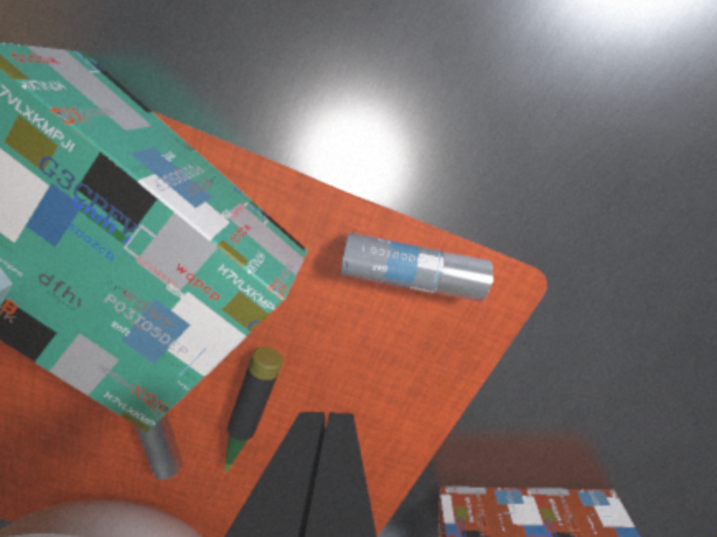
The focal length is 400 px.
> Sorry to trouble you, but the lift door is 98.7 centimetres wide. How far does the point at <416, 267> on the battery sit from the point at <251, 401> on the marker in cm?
12.3cm
